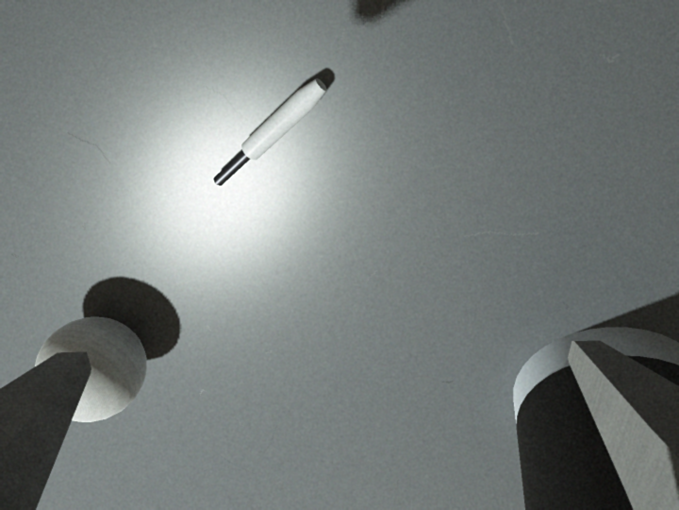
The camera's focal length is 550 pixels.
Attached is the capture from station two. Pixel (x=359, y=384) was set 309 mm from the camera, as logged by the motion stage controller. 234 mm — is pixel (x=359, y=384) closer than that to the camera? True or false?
False
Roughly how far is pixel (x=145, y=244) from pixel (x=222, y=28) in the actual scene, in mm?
Pixel (x=145, y=244) and pixel (x=222, y=28) are 119 mm apart.
